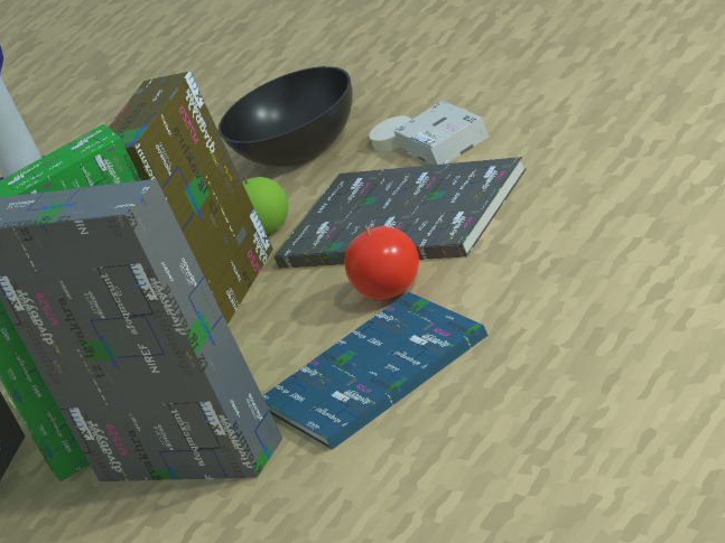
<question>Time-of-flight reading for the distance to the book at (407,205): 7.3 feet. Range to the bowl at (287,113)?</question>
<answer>8.3 feet.</answer>
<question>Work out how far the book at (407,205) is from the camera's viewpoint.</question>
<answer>7.3 feet.</answer>
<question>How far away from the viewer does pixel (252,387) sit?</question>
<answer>6.3 feet.</answer>
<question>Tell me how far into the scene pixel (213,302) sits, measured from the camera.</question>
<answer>6.2 feet.</answer>
